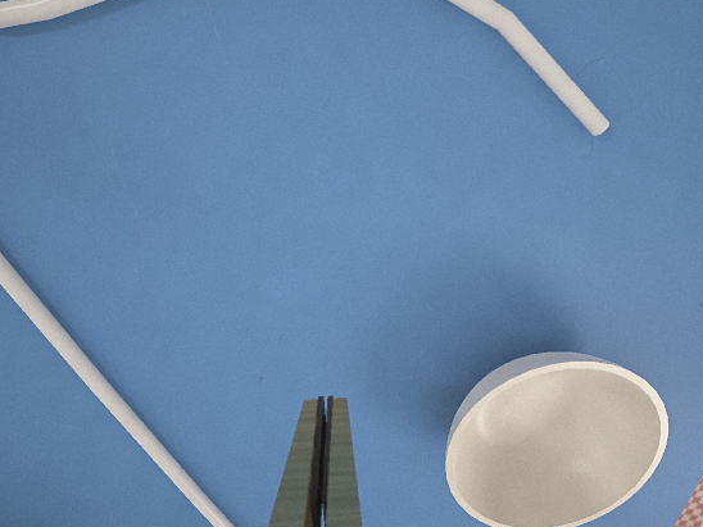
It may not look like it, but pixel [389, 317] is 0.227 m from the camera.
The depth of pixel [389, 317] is 0.227 m.
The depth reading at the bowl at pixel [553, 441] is 0.256 m.
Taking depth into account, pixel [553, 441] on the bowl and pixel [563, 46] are 0.222 m apart.
